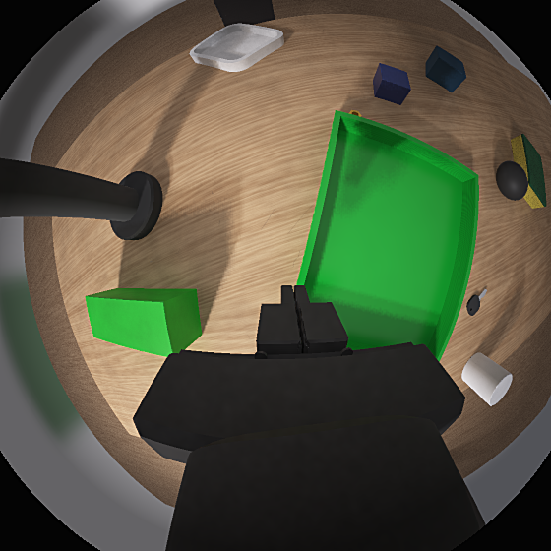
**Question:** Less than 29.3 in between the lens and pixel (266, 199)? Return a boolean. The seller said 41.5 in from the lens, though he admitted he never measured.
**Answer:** true

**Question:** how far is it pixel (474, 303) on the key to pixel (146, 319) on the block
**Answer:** 14.9 in

